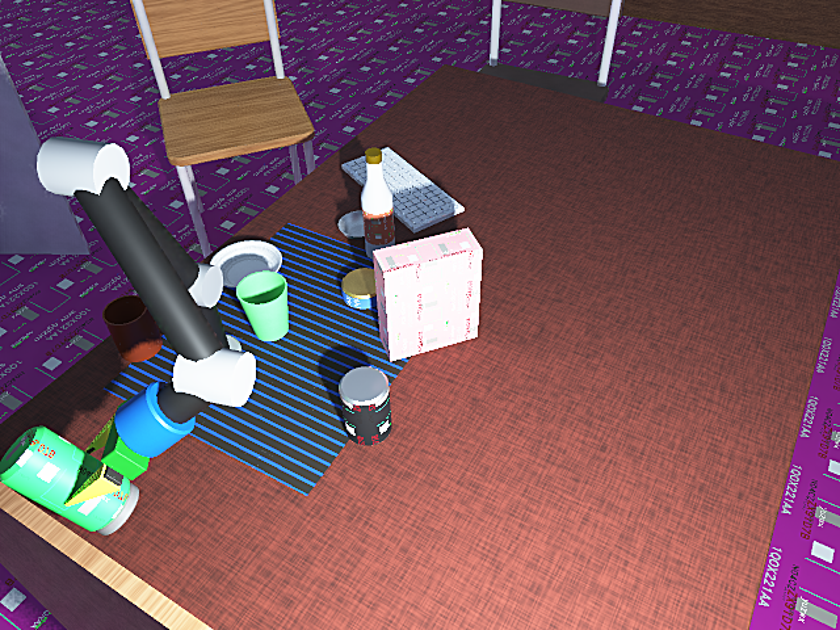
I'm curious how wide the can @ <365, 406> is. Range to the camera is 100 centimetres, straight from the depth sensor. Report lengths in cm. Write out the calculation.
Depth ~ 100.0 cm (your figure)
Edge pixels: (343, 409), (388, 403)
Size in pixels = sqrt((388 - 343)**2 + (409 - 403)**2) = 45 px
Focal length ~ 690 px
Real size = depth * size in pixels / focal length = 100.0 * 45 / 690 = 6.5 cm
